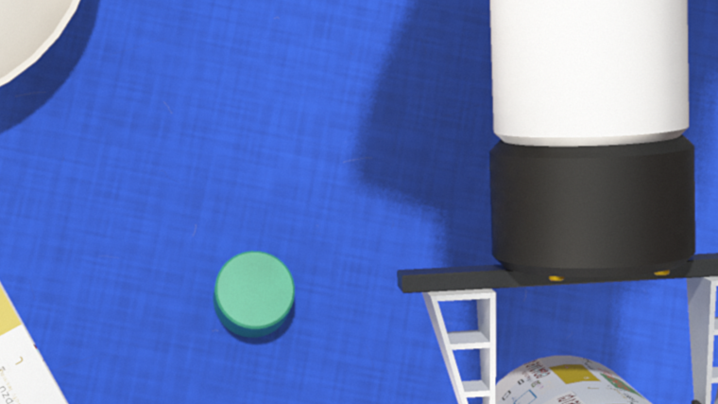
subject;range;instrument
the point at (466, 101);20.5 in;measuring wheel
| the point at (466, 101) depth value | 20.5 in |
